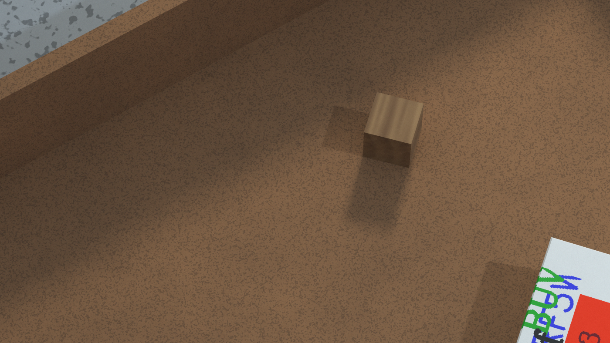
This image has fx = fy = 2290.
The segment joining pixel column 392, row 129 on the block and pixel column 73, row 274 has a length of 181 mm.
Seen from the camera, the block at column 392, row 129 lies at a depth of 1188 mm.
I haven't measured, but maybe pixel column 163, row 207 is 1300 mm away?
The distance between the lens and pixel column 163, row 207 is 1194 mm.
